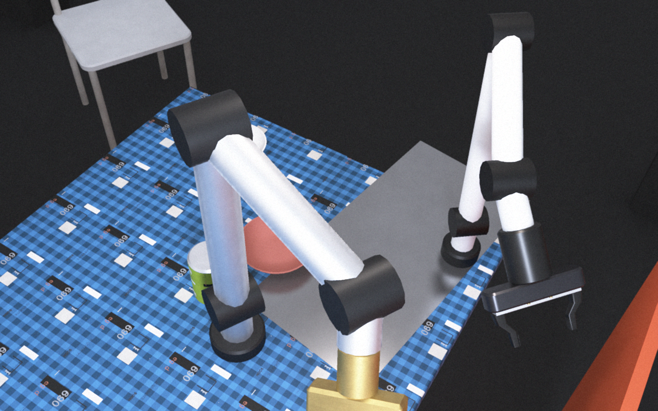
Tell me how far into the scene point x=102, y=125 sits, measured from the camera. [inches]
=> 116.3 in or so.
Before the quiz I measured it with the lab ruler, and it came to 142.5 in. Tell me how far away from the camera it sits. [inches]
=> The depth is 142.5 in.
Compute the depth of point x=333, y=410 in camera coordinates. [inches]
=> 42.6 in from the camera.
